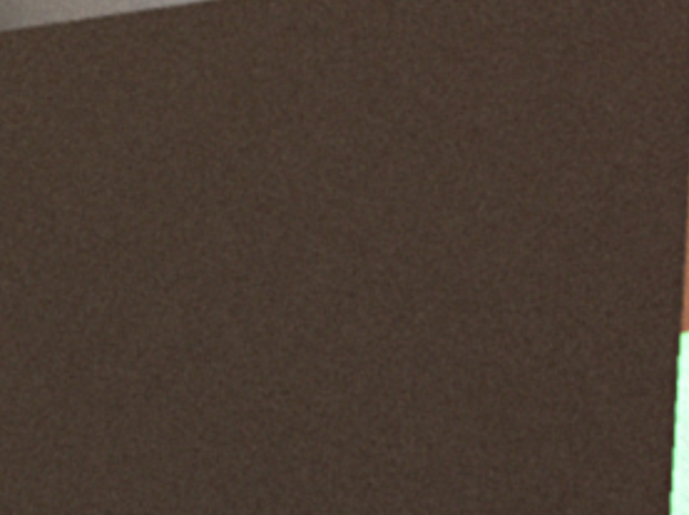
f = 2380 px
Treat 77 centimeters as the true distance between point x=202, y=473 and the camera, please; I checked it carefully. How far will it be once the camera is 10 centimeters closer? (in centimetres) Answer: 67 centimeters
